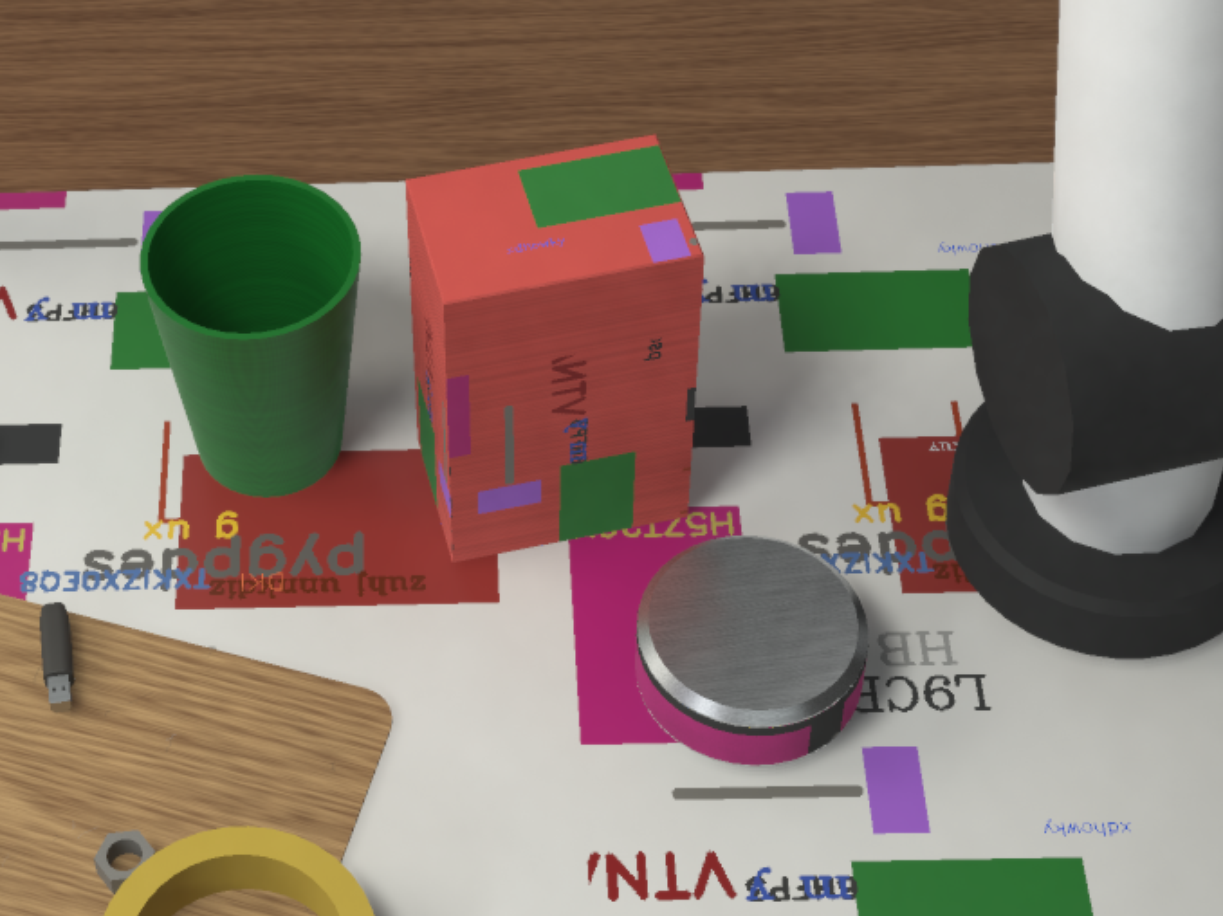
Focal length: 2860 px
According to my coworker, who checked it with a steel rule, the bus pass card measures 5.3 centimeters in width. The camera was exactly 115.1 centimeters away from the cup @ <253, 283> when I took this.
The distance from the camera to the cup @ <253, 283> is 115.1 centimeters.
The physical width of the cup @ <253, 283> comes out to 7.6 centimeters.
